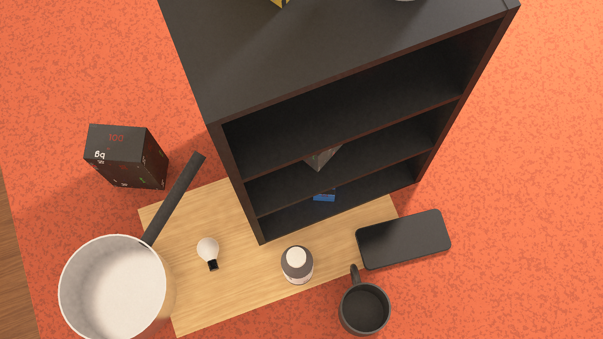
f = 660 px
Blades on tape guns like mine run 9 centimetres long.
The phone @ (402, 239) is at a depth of 114 centimetres.
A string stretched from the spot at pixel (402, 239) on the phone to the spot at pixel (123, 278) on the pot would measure 48 centimetres.
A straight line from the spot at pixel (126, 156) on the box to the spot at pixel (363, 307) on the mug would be 46 centimetres long.
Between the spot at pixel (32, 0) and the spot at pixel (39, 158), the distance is 33 centimetres.
